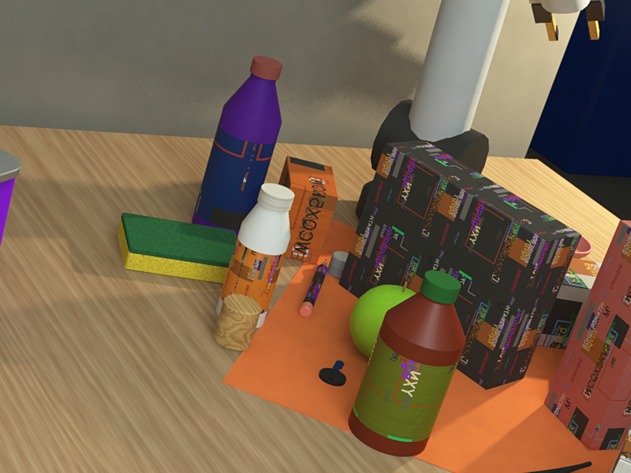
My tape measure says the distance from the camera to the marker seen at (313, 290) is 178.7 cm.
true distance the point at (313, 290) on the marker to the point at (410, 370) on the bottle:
34.9 cm
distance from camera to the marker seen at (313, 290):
178.7 cm
